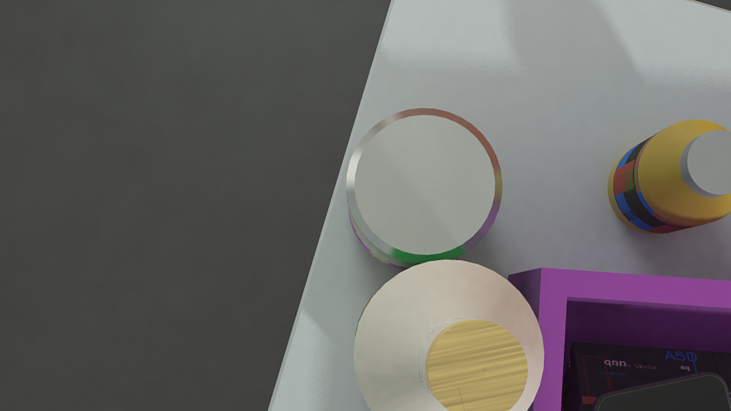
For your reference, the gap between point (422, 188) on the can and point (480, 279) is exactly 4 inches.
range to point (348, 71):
50.5 inches
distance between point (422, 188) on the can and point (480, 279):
4 inches
